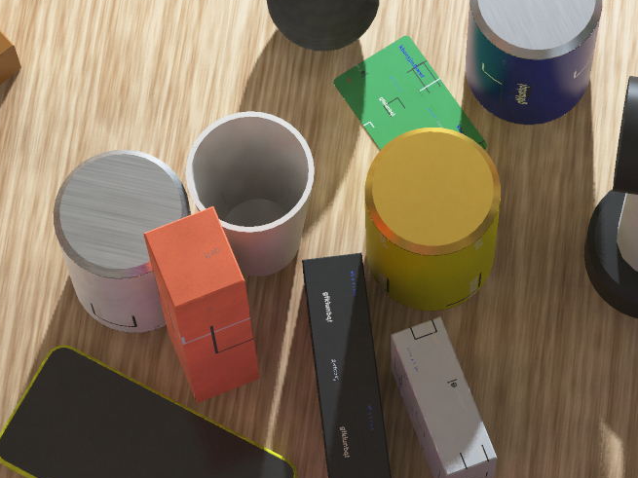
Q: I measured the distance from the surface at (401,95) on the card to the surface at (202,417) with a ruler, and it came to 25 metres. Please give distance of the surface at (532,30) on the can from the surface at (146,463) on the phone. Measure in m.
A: 0.32 metres
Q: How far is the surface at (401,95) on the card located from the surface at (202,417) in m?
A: About 0.23 metres, going by the photo. Is 25 metres a typo?
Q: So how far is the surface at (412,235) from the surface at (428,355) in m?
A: 0.07 metres
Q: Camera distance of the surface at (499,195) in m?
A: 1.56 metres
